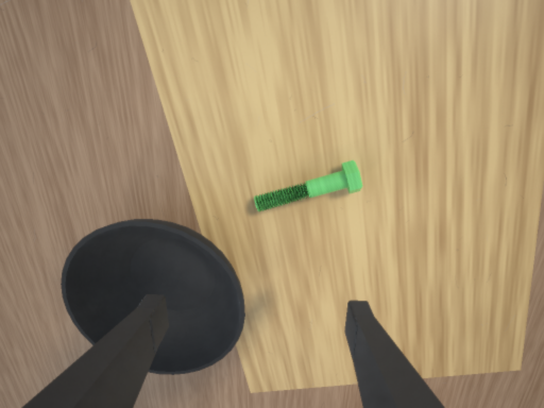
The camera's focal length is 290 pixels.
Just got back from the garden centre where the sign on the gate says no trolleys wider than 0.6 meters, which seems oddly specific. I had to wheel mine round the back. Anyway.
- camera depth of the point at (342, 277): 0.226 meters
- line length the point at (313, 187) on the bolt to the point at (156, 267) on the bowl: 0.138 meters
